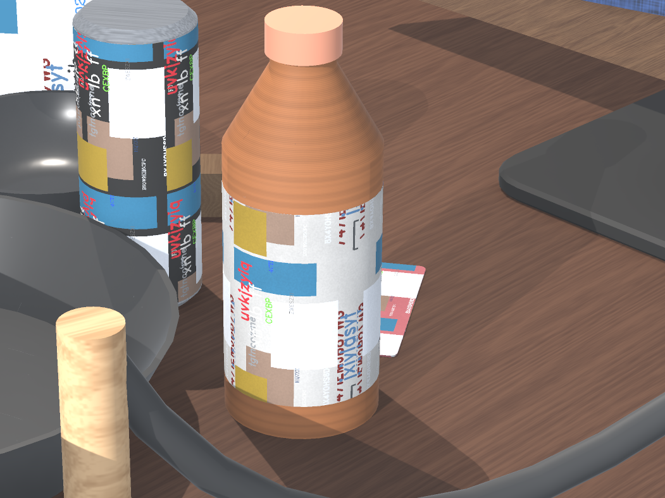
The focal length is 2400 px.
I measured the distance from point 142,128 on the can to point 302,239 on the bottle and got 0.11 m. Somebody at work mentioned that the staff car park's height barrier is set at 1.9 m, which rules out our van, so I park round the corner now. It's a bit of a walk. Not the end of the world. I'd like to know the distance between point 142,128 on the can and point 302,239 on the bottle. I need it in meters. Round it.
0.11 m.
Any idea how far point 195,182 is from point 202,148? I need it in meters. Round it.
0.16 m.
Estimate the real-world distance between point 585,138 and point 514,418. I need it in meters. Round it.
0.24 m.
